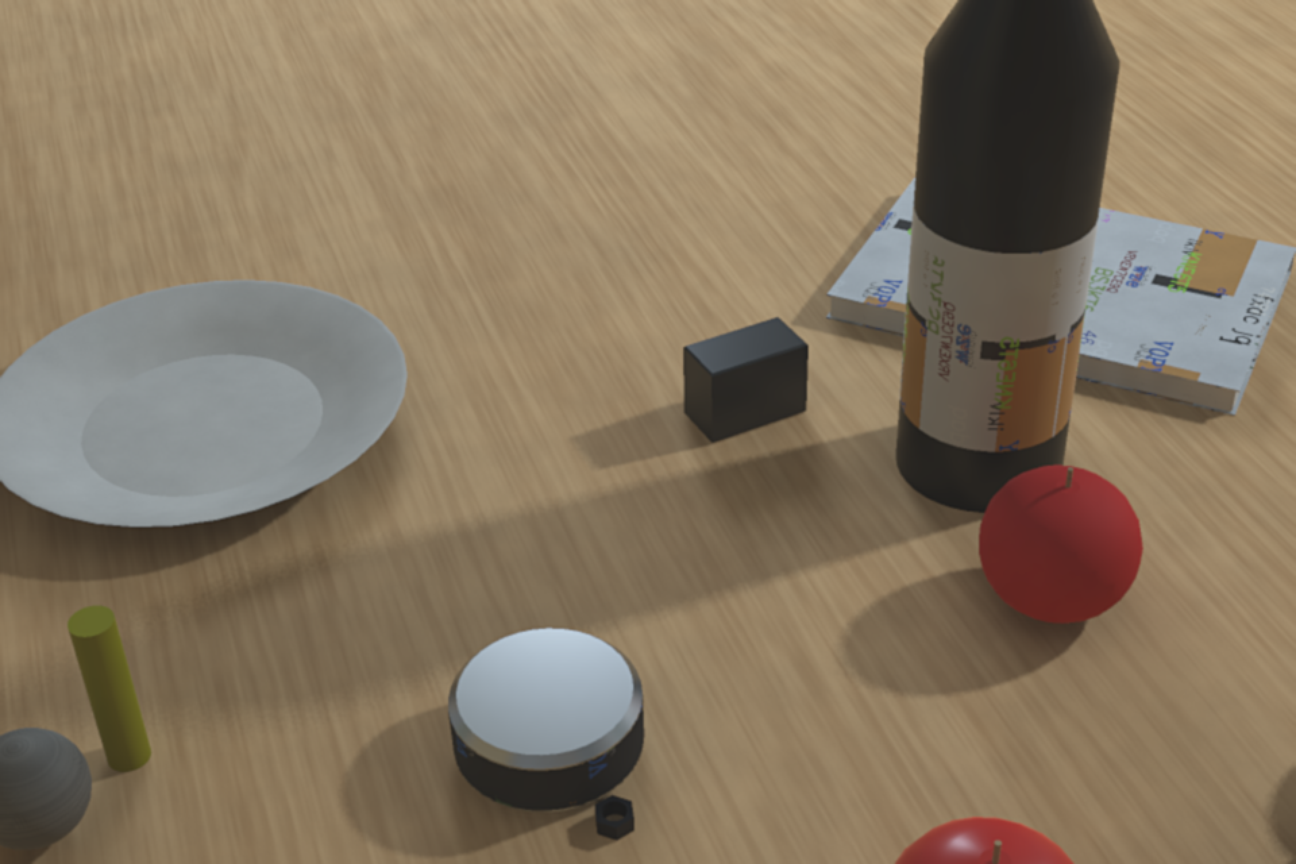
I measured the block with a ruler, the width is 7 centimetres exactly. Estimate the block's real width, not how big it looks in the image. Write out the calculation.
Actual size ≈ 7.0 cm (as stated)
Answer: 7.0 cm
